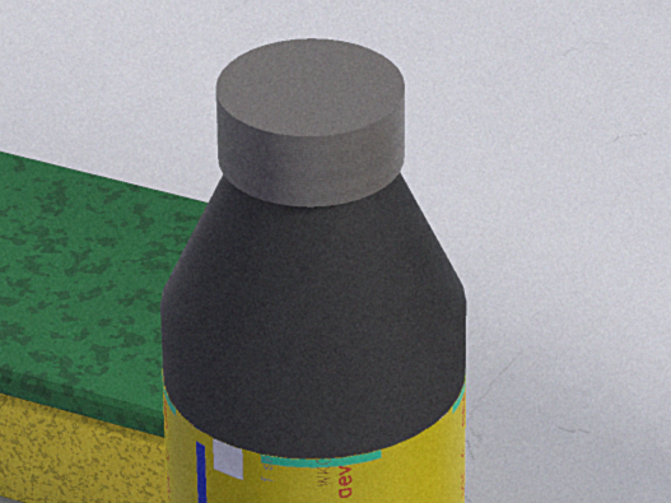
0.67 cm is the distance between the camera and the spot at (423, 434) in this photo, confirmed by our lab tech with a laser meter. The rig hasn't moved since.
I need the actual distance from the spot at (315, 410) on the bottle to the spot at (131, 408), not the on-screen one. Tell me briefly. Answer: Somewhere around 0.109 m.
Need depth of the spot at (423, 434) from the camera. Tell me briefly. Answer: It looks closer to 0.67 m, so I'd double-check that 0.67 cm.
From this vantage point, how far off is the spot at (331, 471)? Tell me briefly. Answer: That's 0.665 m.
